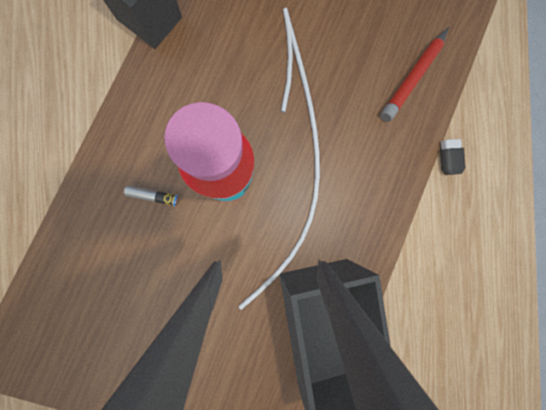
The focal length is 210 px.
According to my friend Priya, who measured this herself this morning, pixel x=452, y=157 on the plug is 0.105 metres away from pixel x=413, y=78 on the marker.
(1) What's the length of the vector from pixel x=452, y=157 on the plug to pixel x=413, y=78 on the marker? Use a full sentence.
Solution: The segment joining pixel x=452, y=157 on the plug and pixel x=413, y=78 on the marker has a length of 0.105 metres.
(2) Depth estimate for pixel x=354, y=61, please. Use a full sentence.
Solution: The z-distance from the camera to pixel x=354, y=61 is 0.246 metres.
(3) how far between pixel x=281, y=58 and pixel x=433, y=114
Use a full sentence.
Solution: The distance from pixel x=281, y=58 to pixel x=433, y=114 is 0.202 metres.
